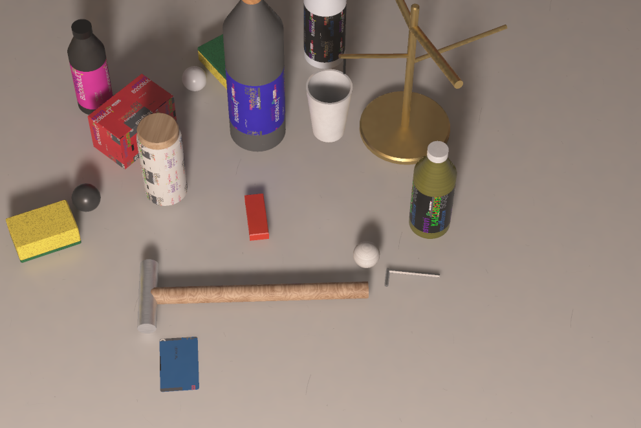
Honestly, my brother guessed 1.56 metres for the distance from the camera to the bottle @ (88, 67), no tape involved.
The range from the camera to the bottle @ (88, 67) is 2.15 metres.
